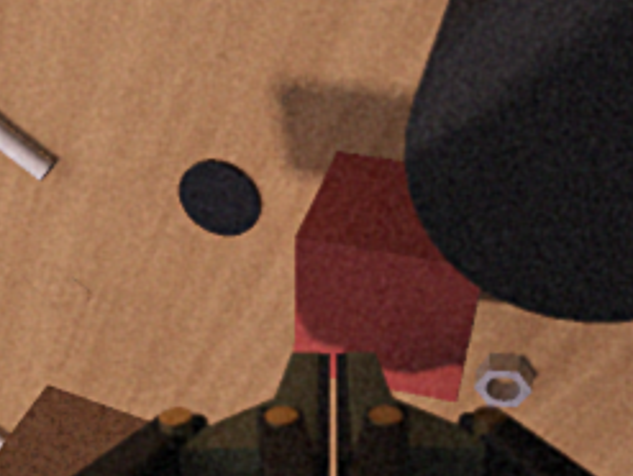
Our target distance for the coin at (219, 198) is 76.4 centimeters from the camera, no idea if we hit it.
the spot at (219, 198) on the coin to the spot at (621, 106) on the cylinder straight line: 10.9 centimeters
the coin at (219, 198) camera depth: 17.9 centimeters
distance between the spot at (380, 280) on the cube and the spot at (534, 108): 5.4 centimeters
